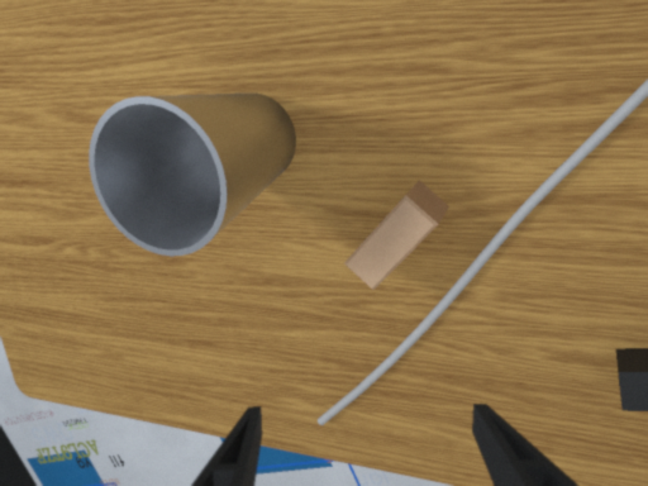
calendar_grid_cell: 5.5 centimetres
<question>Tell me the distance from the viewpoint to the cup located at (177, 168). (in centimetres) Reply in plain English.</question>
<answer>31.5 cm or so.</answer>
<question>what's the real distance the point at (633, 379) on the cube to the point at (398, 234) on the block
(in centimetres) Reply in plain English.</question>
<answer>approx 13.4 cm</answer>
